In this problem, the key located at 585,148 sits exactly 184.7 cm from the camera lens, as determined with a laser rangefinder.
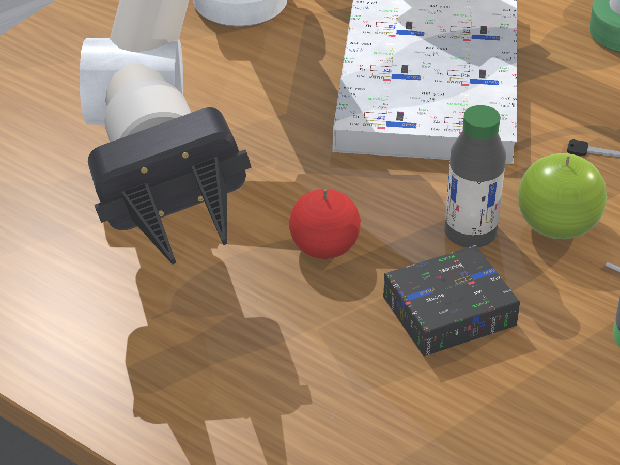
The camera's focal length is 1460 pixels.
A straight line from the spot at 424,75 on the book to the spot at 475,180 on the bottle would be 30.2 cm long.
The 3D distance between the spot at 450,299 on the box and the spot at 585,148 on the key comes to 36.4 cm.
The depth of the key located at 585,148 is 184.7 cm.
